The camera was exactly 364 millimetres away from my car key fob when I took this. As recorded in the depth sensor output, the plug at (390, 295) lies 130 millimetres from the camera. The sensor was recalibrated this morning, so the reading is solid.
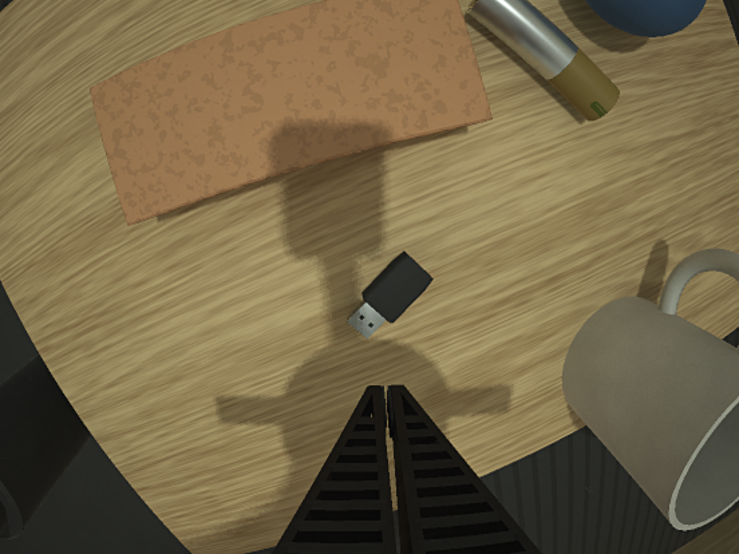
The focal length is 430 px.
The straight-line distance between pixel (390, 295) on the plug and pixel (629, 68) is 119 millimetres.
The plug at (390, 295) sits 130 millimetres from the camera.
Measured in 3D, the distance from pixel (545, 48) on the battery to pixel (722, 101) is 100 millimetres.
